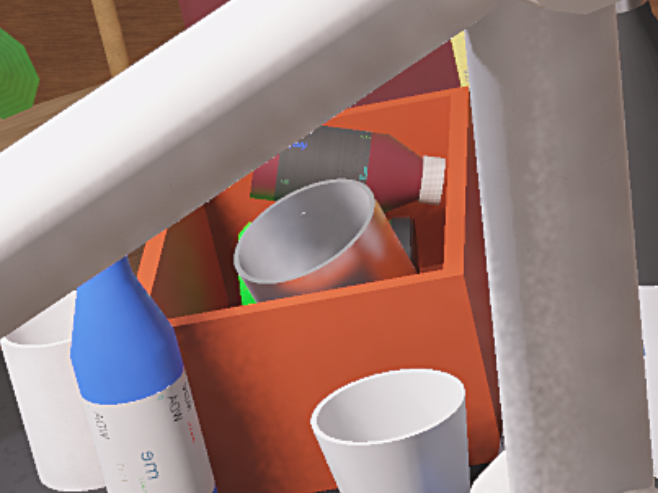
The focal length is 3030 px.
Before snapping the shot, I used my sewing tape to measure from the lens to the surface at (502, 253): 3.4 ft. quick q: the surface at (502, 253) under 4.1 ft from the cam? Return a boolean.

true

